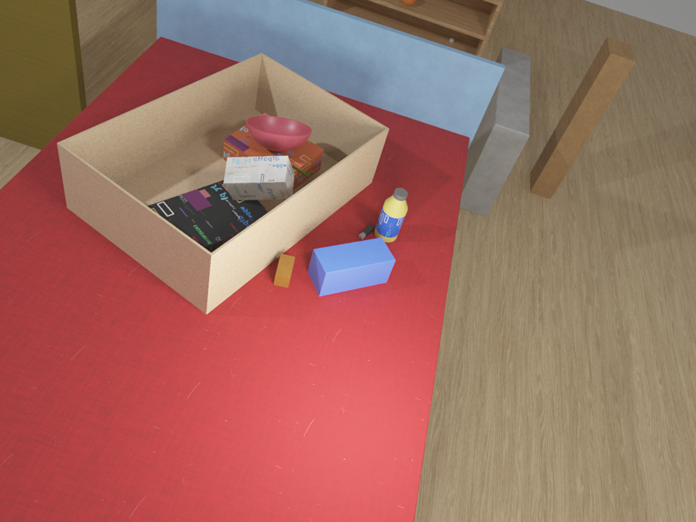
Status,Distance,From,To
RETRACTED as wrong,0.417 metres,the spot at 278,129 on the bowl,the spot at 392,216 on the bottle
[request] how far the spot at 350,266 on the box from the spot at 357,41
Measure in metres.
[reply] Around 0.768 metres, point to point.
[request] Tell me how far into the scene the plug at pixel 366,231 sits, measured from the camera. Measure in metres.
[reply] Roughly 1.413 metres.
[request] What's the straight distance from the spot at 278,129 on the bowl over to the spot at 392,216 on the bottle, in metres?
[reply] They're about 0.369 metres apart.
